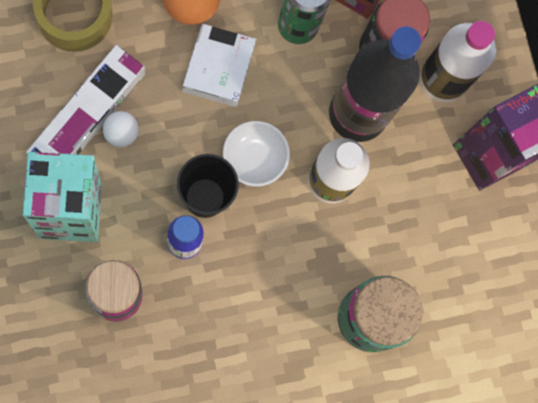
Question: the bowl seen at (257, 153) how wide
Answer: Just about 0.07 m.

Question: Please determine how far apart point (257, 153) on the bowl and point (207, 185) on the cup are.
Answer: ~0.08 m

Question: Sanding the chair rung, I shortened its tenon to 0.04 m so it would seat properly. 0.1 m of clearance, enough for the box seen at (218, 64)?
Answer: yes

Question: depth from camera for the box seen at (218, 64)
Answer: It's roughly 1.49 m from the lens.

